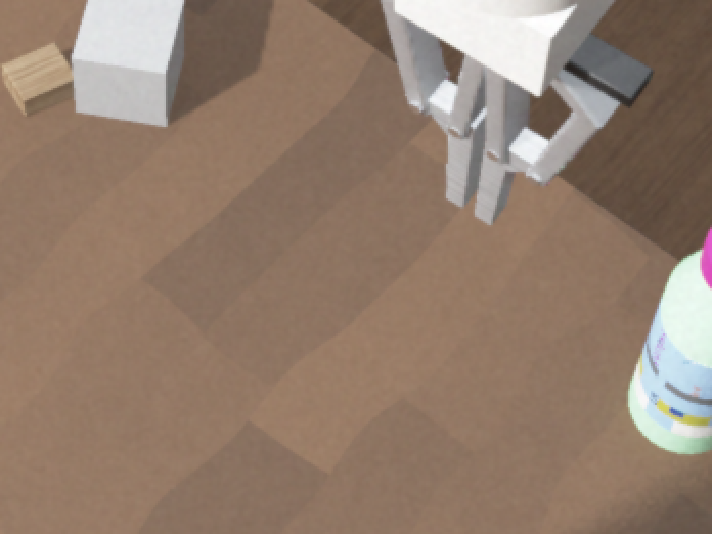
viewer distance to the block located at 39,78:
90.8 cm.
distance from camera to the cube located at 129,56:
88.6 cm.
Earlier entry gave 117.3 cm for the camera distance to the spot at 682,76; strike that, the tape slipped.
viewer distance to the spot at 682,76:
193.1 cm.
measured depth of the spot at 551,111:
190.2 cm.
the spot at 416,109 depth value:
67.7 cm.
